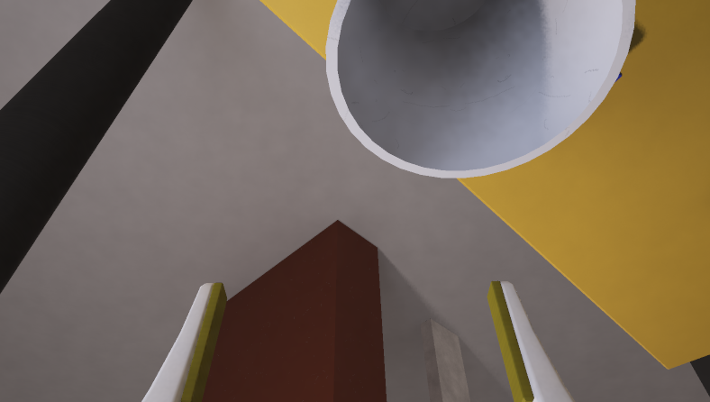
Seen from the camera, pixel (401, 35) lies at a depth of 19.4 centimetres.
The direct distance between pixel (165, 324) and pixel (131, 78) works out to 157.2 centimetres.
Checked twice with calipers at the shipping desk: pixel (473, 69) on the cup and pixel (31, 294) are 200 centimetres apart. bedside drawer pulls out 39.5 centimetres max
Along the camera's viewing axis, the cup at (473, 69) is 17.2 centimetres out.
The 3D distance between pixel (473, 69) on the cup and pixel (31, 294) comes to 200 centimetres.
